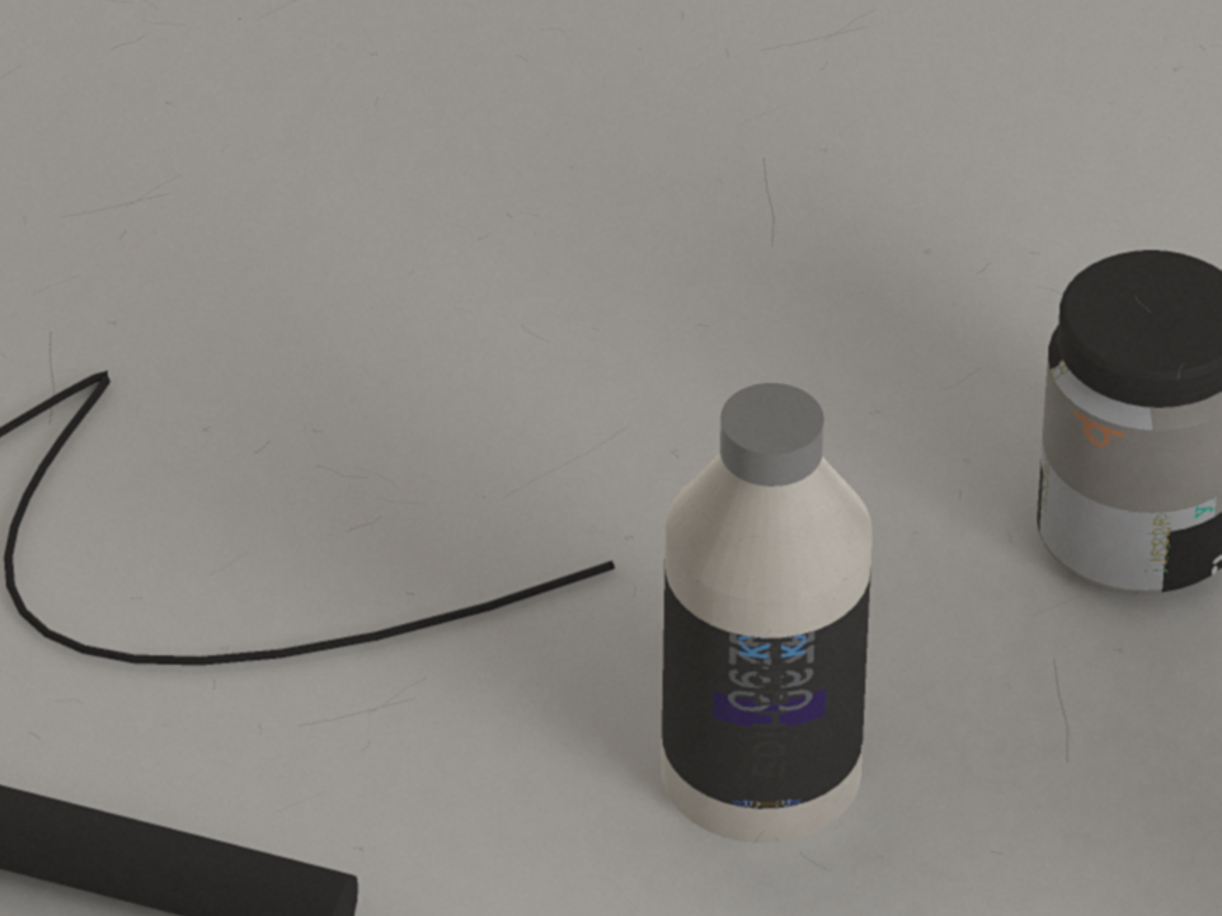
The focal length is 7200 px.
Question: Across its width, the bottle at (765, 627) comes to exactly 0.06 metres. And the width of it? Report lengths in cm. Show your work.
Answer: True size = 6.0 cm (your figure)
Answer: 6.0 cm
